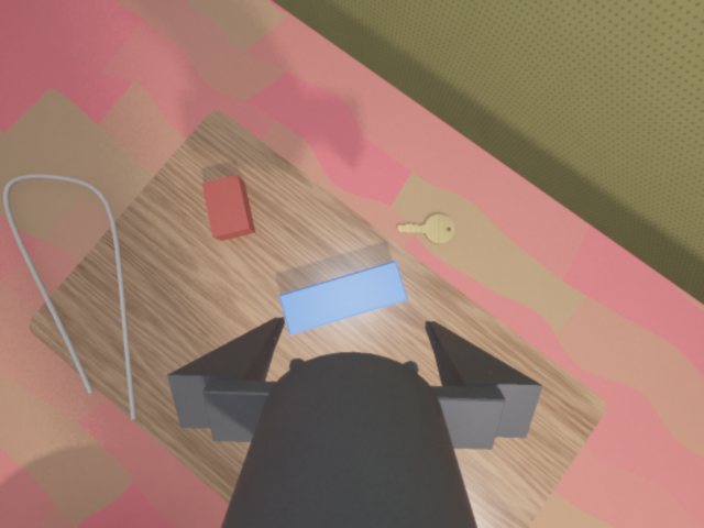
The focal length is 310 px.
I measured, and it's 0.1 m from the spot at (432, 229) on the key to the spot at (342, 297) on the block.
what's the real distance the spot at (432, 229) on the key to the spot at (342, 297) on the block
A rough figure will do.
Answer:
0.1 m
